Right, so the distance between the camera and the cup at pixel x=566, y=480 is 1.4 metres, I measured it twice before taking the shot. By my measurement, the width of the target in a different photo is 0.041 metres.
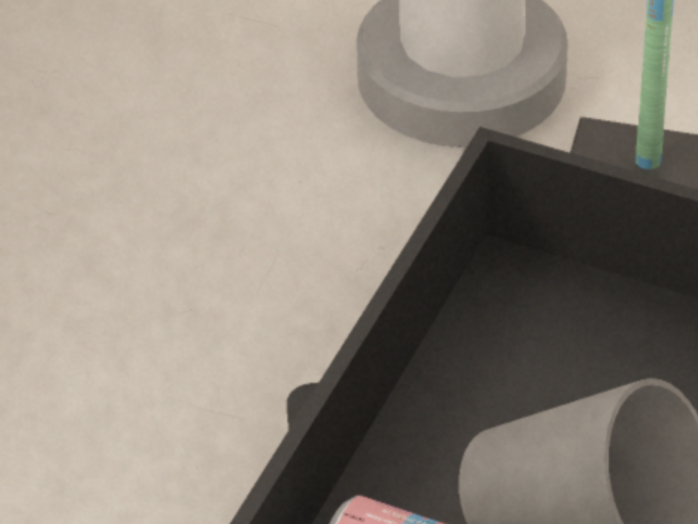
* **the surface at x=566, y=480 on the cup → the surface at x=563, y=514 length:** 0.02 metres
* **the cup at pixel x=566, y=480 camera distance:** 1.4 metres
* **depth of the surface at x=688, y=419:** 1.45 metres
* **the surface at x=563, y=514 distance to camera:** 1.41 metres
